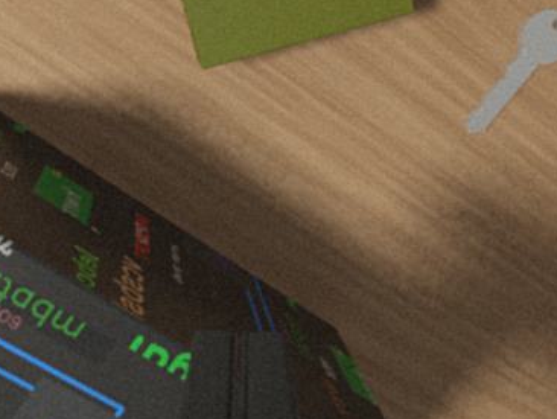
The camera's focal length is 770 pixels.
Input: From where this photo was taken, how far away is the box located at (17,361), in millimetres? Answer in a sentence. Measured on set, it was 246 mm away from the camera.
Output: The distance from the camera to the box located at (17,361) is 246 mm.
